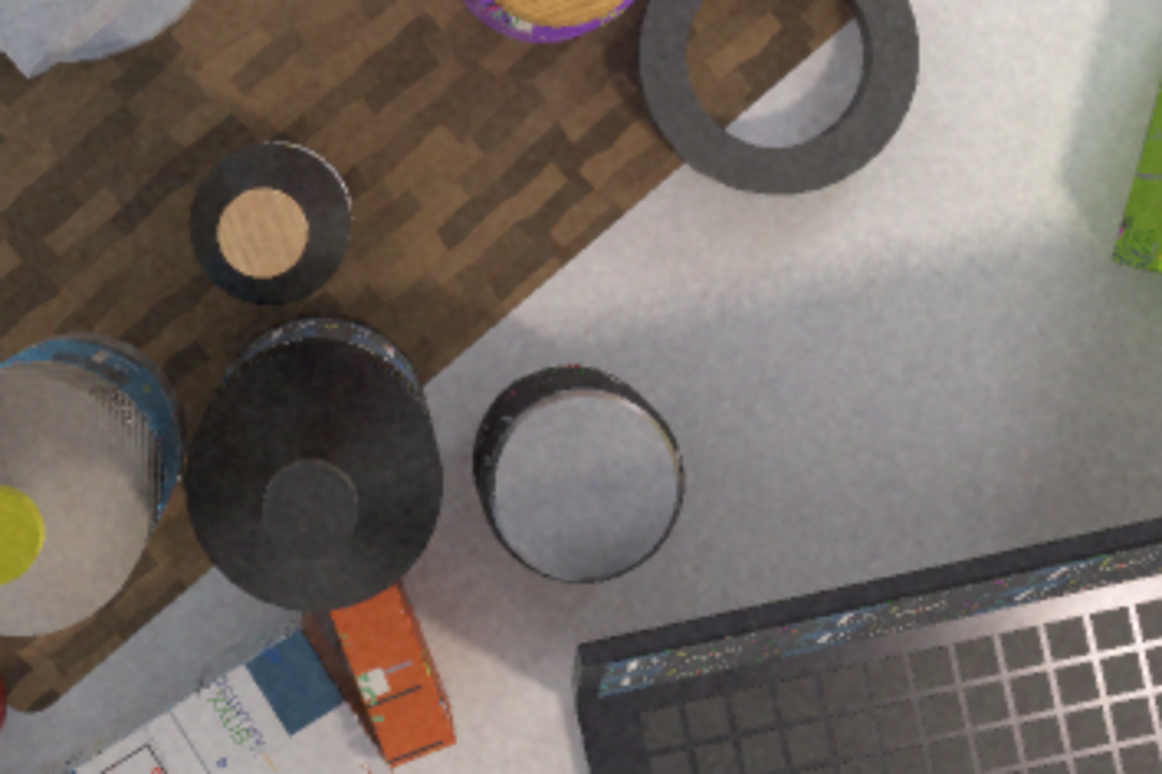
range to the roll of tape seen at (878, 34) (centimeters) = 124.5
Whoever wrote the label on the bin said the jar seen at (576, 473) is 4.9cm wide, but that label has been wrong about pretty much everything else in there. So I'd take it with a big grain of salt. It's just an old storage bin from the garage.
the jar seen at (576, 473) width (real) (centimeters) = 8.6
